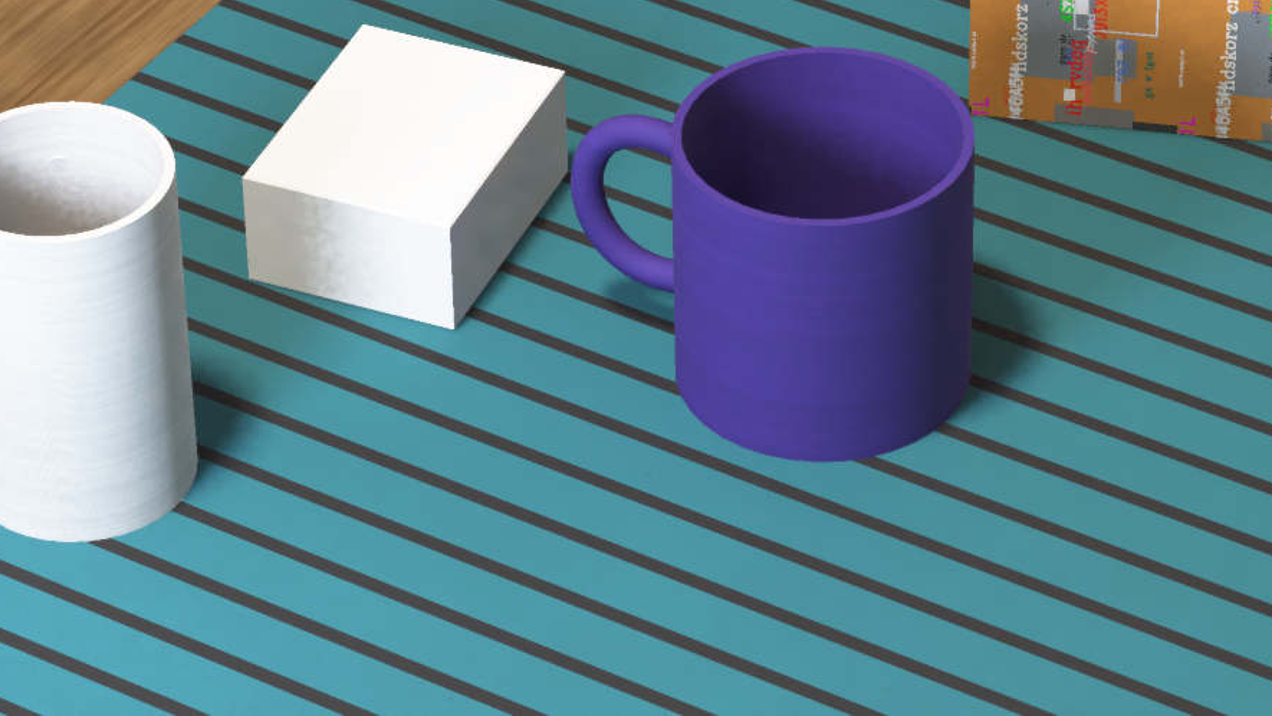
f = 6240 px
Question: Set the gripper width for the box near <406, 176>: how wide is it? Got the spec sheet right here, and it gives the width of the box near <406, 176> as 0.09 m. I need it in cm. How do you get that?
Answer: True size ~ 9.0 cm (as stated)
So the width is 9.0 cm.
